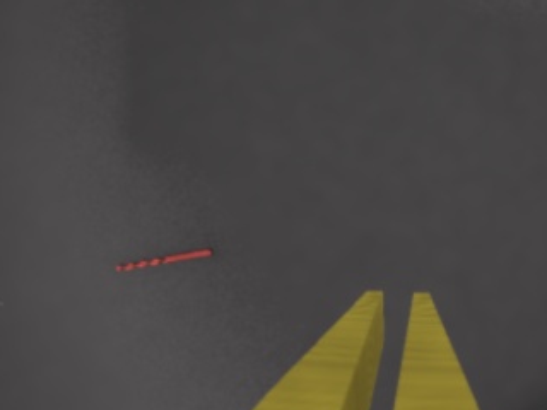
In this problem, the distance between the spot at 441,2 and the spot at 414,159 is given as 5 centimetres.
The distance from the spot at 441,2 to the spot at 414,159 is 5 centimetres.
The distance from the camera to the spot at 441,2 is 15 centimetres.
